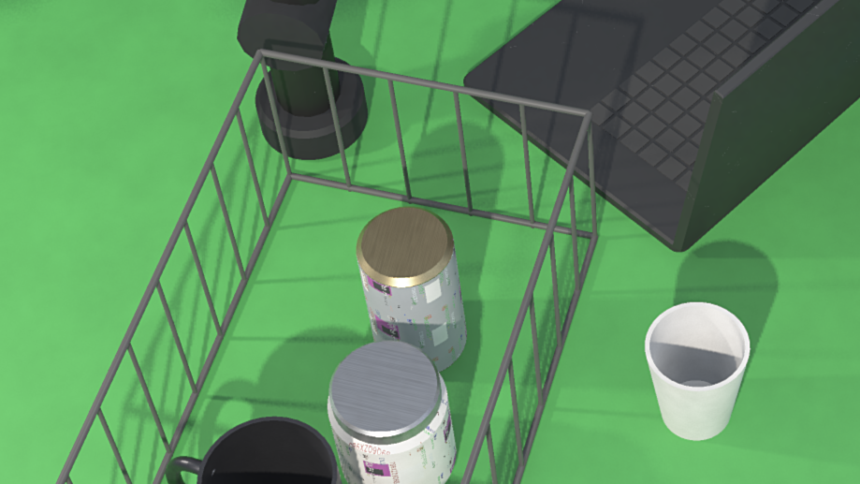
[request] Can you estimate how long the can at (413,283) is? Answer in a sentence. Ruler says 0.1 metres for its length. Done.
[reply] It's 0.1 metres long.
